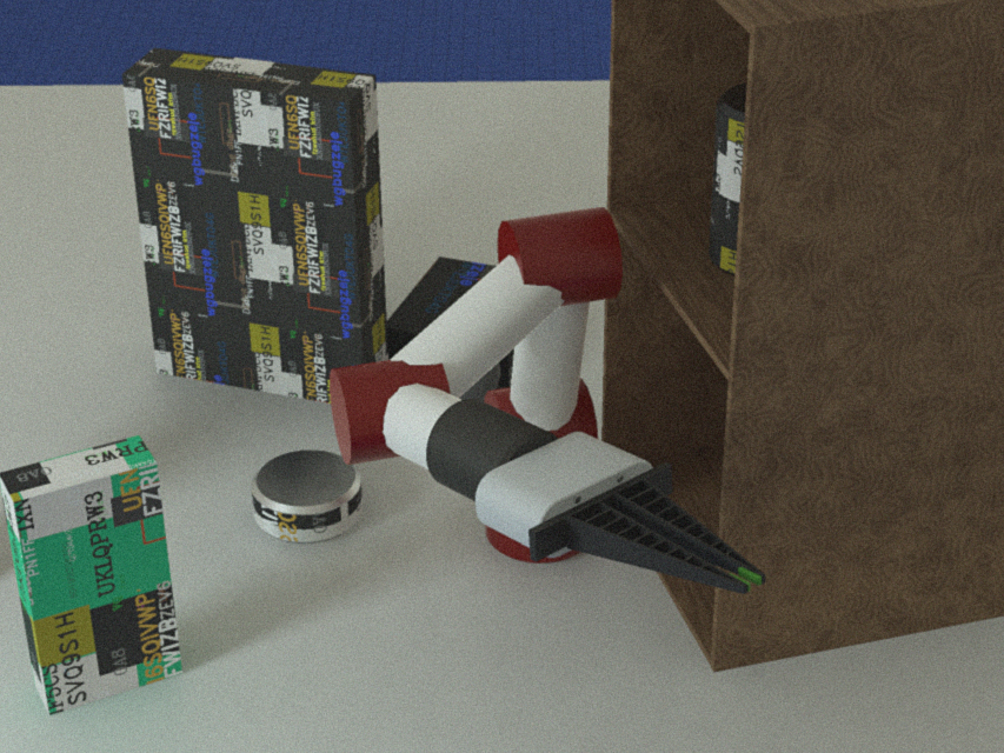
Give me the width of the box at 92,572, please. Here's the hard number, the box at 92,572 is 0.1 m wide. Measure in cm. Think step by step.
Actual size = 10.0 cm (as stated)
No estimate is needed, so the answer is 10.0 cm.
